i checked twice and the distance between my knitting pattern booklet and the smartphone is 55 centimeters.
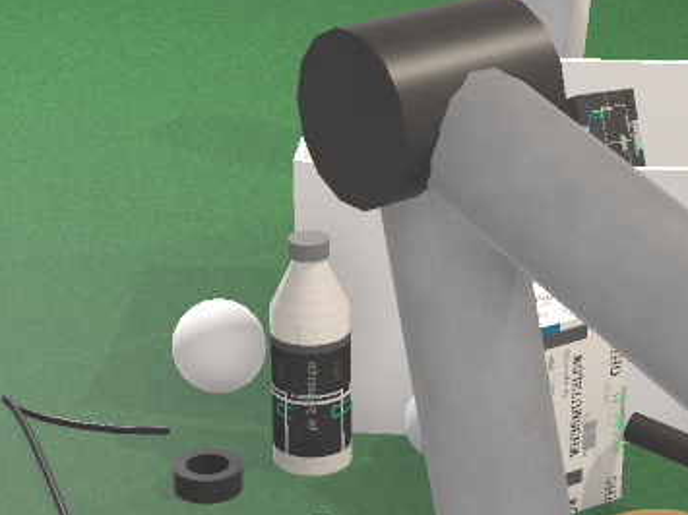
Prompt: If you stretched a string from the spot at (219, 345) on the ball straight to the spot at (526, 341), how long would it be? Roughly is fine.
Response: 70 centimeters.

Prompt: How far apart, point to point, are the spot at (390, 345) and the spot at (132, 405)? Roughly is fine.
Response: 22 centimeters.

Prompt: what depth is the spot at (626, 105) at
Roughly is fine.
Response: 171 centimeters.

